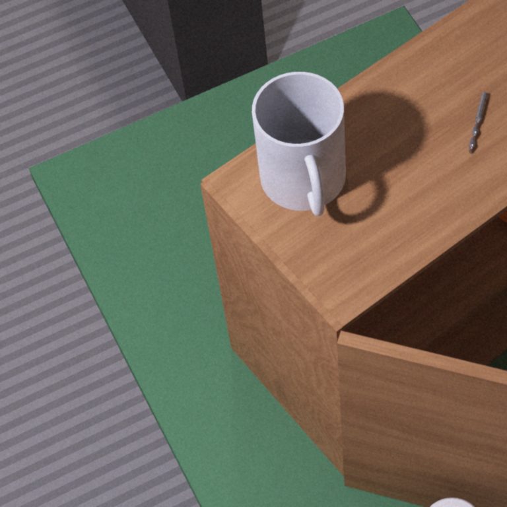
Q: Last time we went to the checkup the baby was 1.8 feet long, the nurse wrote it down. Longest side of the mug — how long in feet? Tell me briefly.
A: 0.4 feet or so.
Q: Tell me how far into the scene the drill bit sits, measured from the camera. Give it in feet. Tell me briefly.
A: 5 feet, roughly.
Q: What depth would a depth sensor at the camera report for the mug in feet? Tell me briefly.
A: Around 4.9 feet.
